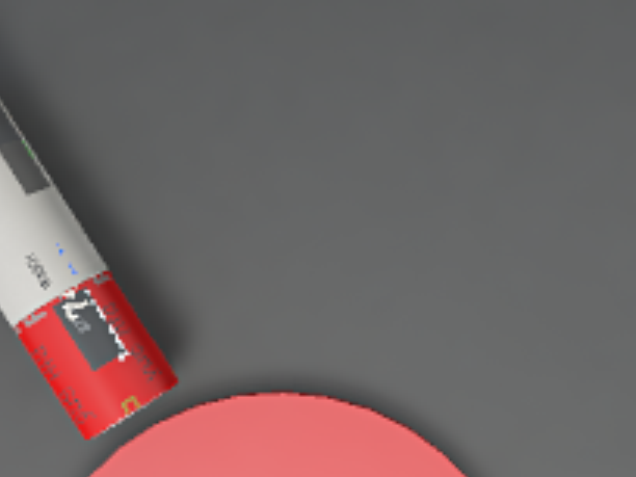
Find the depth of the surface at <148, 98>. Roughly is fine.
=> approximately 26 centimeters
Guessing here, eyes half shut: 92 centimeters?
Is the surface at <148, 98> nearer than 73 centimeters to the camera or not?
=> yes
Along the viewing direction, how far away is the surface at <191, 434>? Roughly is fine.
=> approximately 26 centimeters
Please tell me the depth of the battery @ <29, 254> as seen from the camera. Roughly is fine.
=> approximately 24 centimeters
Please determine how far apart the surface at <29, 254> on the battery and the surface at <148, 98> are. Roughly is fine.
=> approximately 4 centimeters
